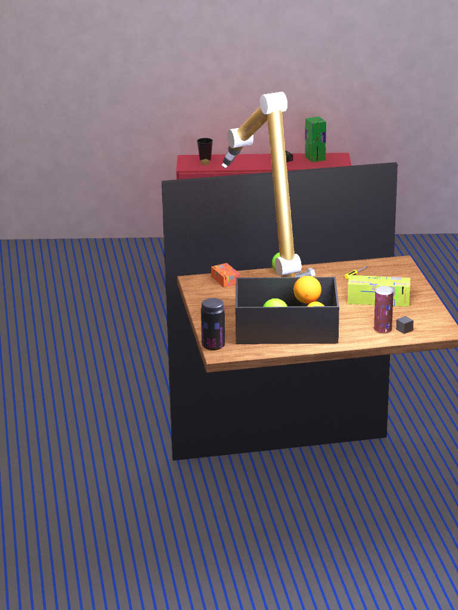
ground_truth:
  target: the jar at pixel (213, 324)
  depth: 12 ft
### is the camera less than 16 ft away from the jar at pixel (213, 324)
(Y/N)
Y

